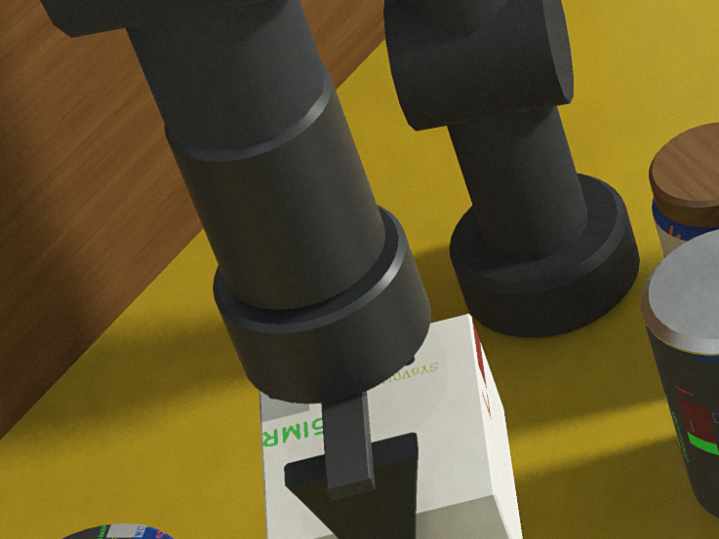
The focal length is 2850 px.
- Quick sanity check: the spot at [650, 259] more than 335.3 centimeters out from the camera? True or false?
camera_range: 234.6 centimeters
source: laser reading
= false
